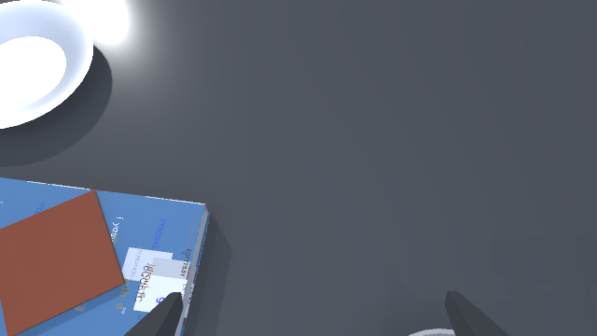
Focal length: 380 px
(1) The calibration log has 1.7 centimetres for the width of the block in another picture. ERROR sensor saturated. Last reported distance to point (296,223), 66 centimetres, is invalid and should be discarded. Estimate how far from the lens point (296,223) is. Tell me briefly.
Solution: Point (296,223) sits 32.5 centimetres from the camera.
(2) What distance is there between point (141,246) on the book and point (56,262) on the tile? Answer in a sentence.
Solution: Measured in 3D, the distance from point (141,246) on the book to point (56,262) on the tile is 6 centimetres.
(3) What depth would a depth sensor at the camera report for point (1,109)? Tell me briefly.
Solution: The camera is separated from point (1,109) by 35.6 centimetres.
